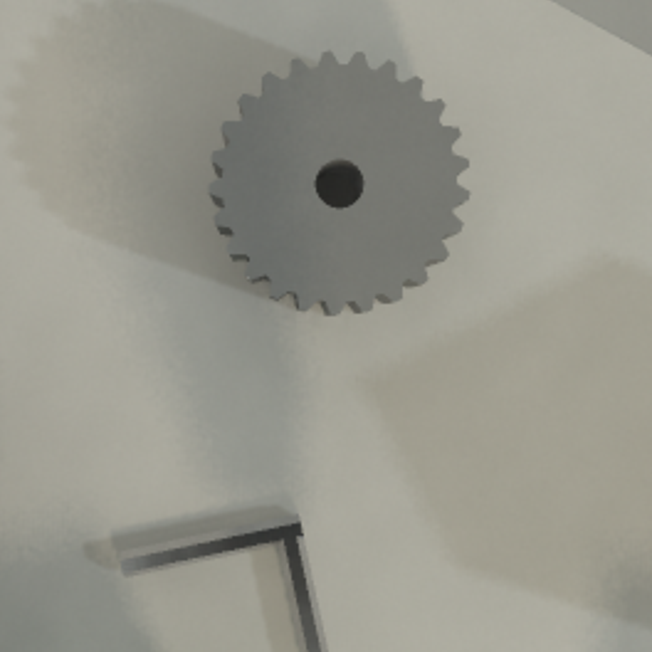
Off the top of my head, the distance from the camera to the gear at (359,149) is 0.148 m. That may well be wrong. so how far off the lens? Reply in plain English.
The gear at (359,149) sits 0.168 m from the camera.
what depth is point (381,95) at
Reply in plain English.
The distance from the camera to point (381,95) is 0.168 m.
